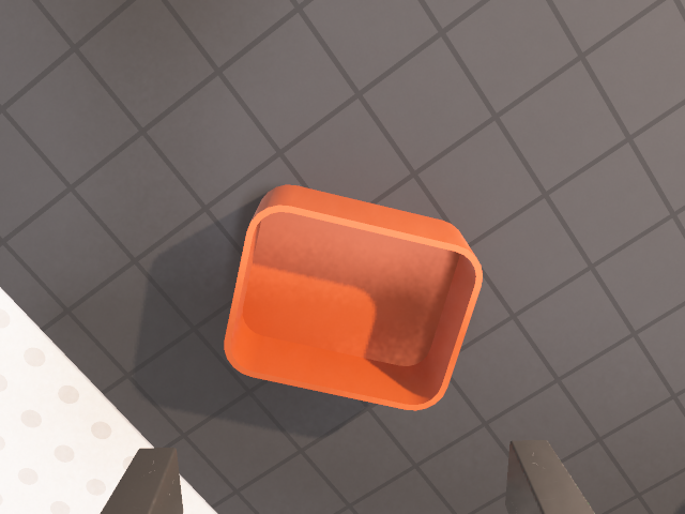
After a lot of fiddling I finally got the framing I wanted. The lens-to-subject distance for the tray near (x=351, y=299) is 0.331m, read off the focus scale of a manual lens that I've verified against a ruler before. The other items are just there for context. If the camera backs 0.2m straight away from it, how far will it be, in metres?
0.531m

